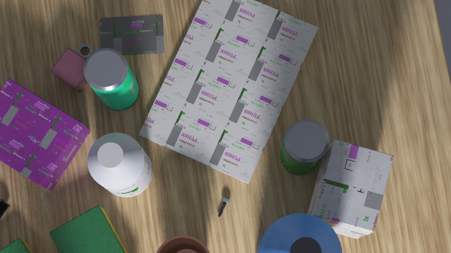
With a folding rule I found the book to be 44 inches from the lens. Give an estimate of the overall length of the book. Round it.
9 inches

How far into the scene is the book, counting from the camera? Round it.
44 inches

